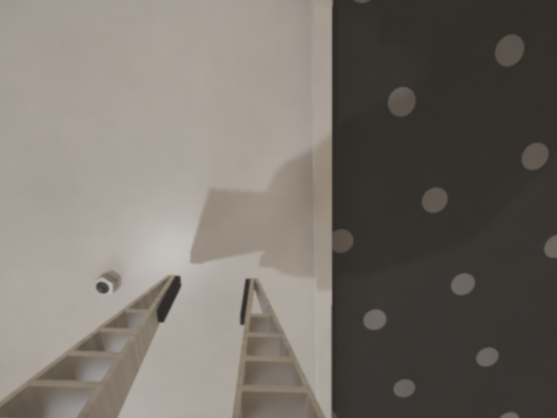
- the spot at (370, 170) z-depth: 0.133 metres
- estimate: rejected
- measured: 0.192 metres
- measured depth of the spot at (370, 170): 0.192 metres
